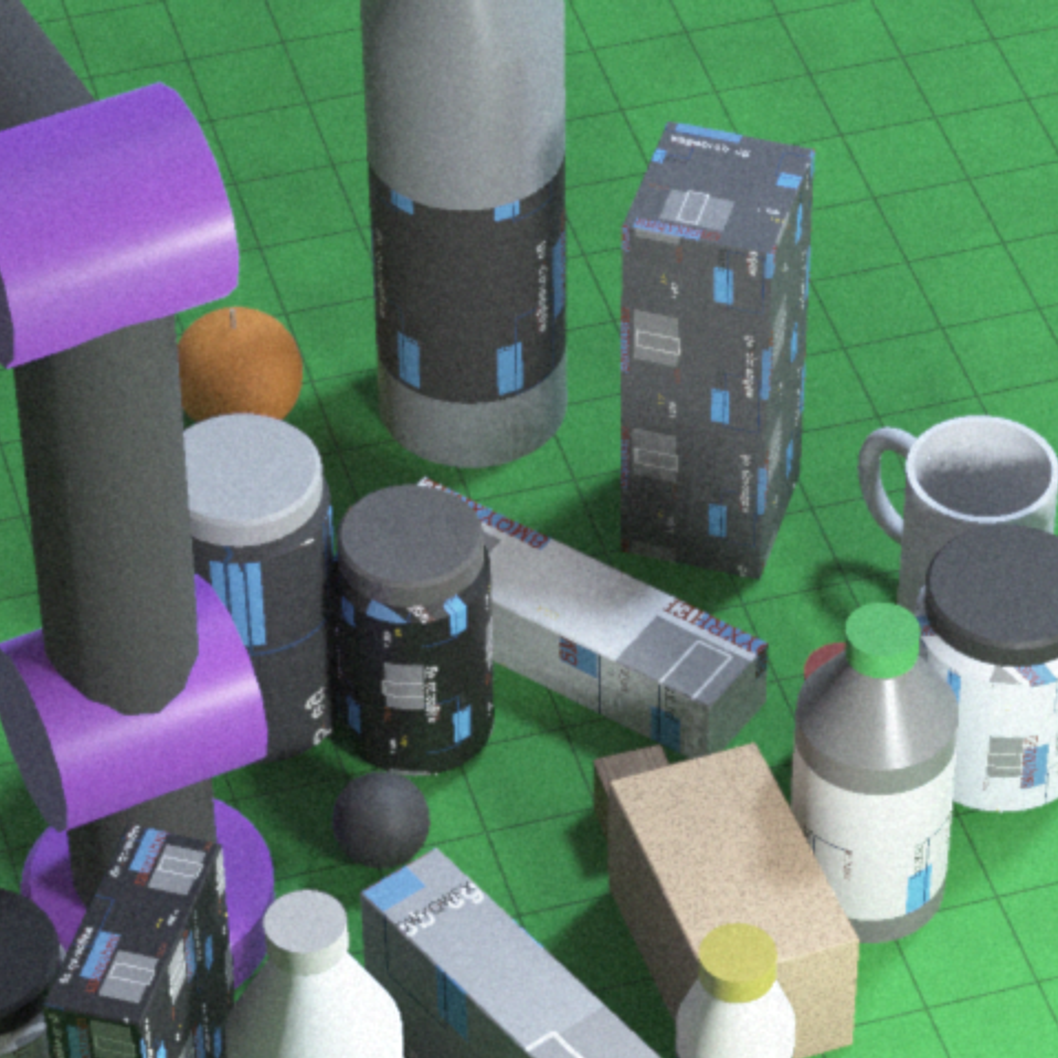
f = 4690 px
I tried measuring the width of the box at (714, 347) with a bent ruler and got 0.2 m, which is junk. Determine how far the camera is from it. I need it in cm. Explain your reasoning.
Real span ≈ 8.3 cm
Endpoints: (621, 346), (804, 354)
Span in pixels = √((804 - 621)² + (354 - 346)²) = 183 px
Distance = focal length × real span / span in pixels = 4690 × 8.3 / 183 = 212.7 cm
